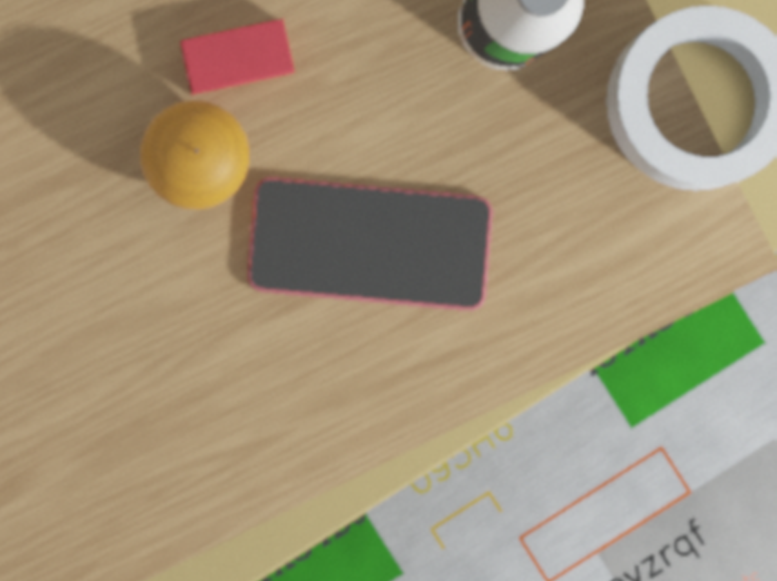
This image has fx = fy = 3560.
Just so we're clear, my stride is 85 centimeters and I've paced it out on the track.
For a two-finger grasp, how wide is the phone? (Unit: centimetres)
7 centimeters

